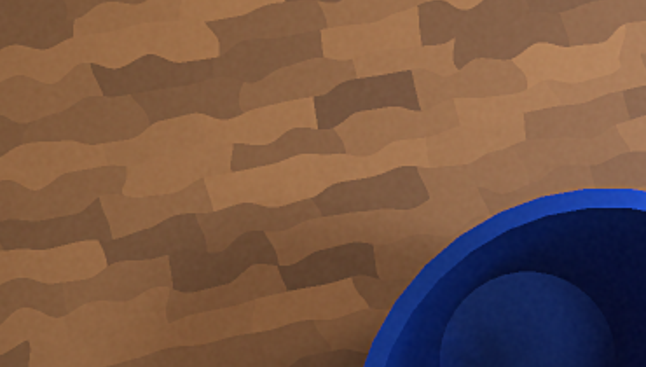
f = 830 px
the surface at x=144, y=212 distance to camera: 0.248 m
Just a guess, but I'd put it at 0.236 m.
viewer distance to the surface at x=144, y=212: 0.248 m
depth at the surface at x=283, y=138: 0.244 m
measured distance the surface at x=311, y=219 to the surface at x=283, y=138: 0.025 m
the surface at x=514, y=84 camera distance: 0.237 m
